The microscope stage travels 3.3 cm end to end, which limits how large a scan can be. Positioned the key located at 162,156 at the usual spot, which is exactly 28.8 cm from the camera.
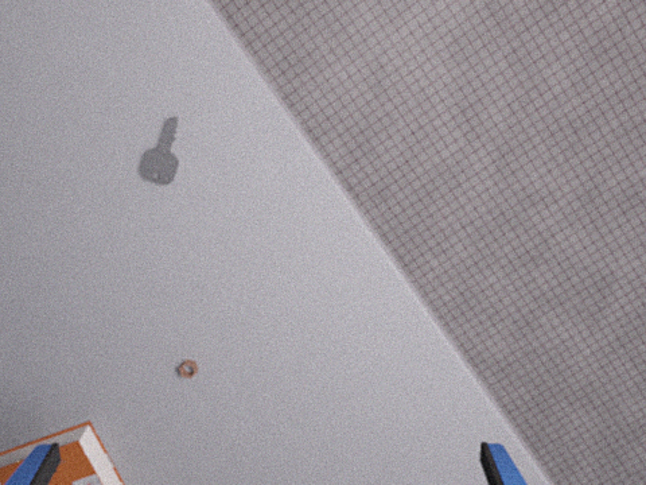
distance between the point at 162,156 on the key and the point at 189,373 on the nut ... 10.1 cm.
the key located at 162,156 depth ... 28.8 cm.
